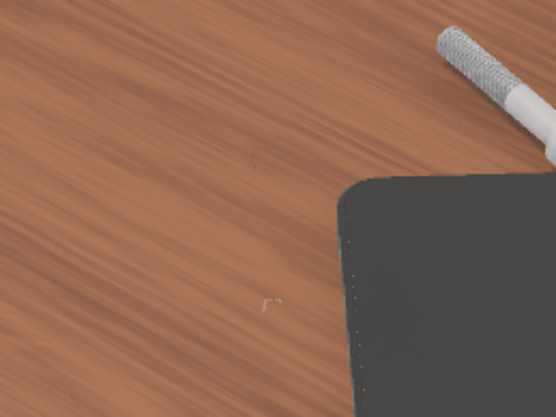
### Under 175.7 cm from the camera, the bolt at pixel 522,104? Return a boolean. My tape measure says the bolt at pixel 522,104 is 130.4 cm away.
true

